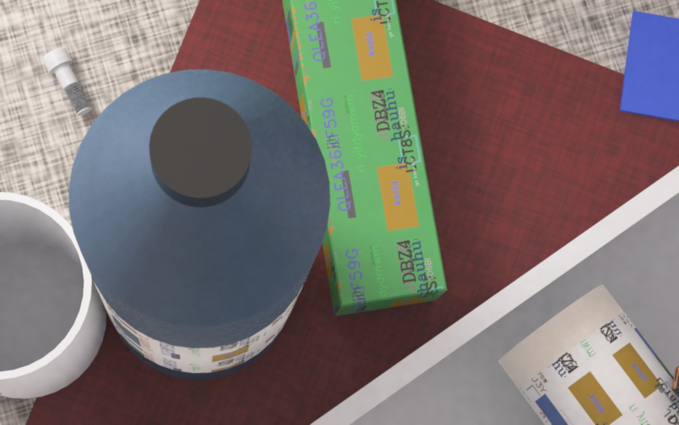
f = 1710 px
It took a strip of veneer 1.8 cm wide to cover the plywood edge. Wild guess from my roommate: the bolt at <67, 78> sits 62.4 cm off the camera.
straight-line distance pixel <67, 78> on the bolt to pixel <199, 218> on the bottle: 30.4 cm.
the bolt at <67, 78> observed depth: 80.8 cm.
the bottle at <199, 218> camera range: 52.4 cm.
